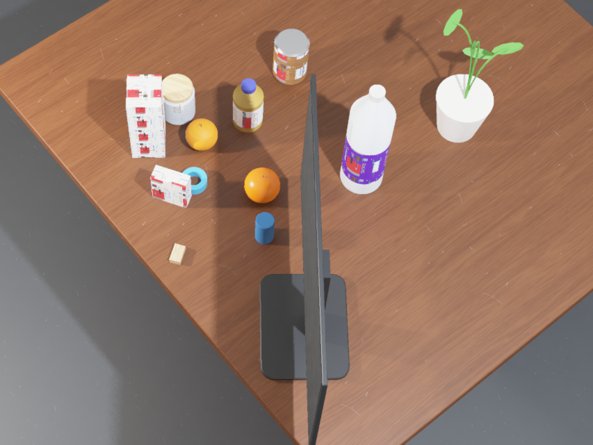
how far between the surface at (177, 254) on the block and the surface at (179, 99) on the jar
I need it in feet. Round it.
1 ft

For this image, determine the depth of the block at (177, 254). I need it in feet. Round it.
8 ft

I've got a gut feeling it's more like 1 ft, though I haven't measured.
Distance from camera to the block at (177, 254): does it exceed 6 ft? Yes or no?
yes

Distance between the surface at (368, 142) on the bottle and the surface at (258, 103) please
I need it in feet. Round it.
1 ft

